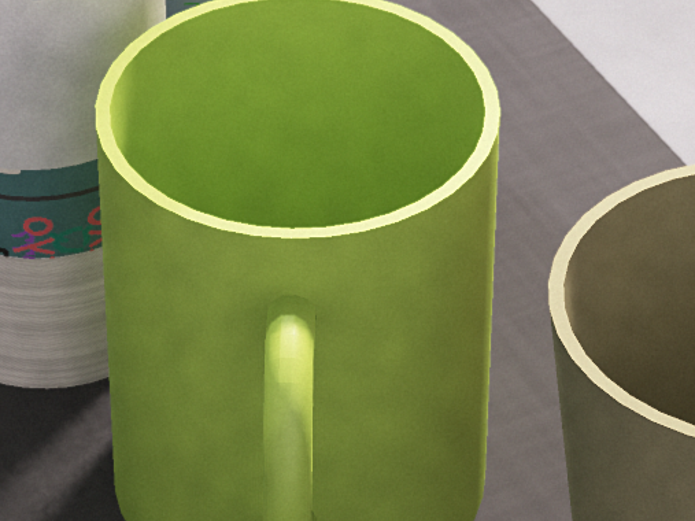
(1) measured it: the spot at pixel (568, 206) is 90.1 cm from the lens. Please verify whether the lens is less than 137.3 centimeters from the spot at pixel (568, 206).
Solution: Yep.
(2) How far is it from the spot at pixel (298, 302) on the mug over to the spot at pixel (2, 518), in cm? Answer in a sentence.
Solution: It comes to 11.8 centimeters.
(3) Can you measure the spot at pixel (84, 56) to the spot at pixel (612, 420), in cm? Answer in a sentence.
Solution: It comes to 16.4 centimeters.
